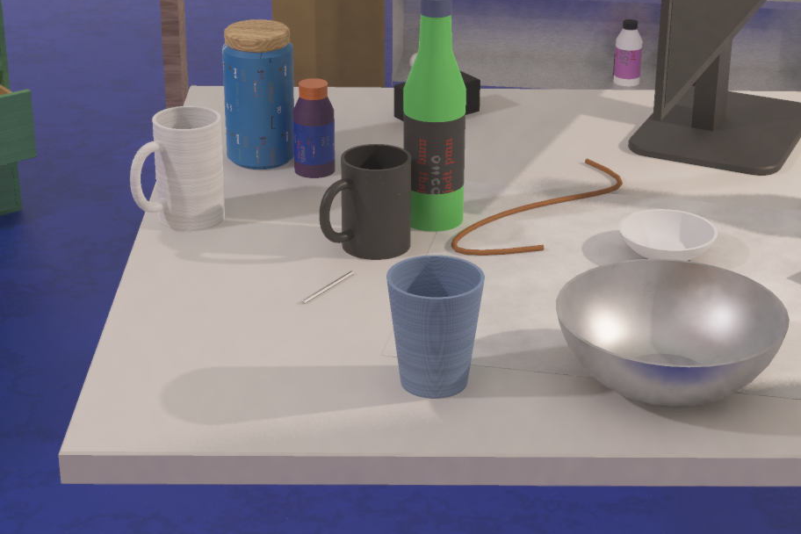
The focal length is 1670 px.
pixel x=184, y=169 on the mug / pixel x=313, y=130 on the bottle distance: 0.18 metres
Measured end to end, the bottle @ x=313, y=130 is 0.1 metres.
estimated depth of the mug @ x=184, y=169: 1.53 metres
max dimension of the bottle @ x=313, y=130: 0.1 metres
